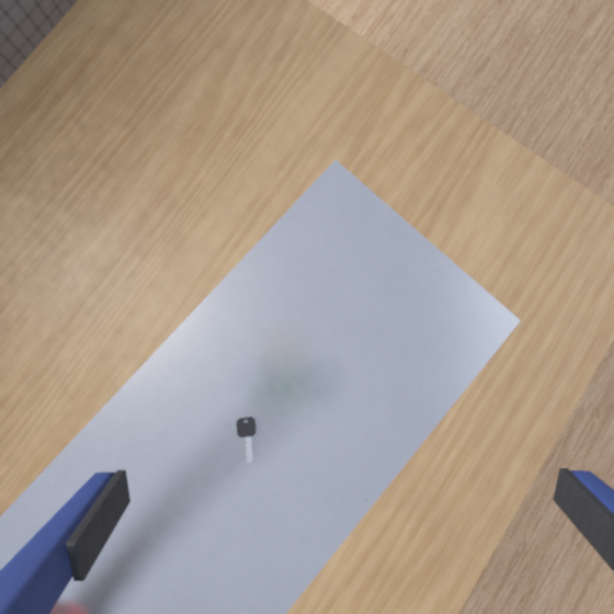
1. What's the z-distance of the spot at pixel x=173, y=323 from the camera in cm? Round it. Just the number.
38
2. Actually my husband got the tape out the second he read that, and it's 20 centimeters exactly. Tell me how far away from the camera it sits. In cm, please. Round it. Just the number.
20
